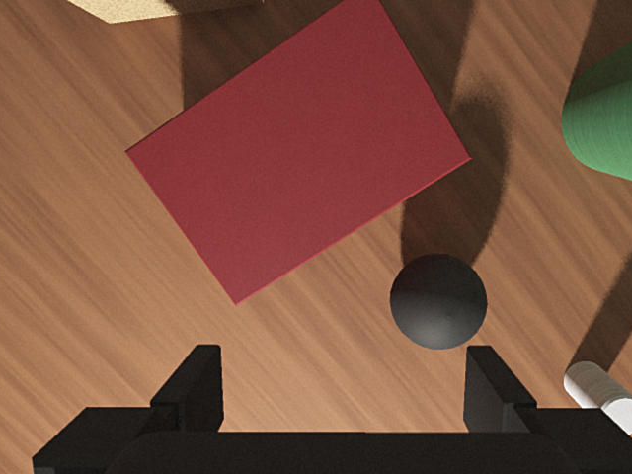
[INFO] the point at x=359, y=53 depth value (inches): 5.5
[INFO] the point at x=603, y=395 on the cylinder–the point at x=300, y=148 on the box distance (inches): 6.8
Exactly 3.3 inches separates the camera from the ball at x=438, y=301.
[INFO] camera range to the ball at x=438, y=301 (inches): 3.3
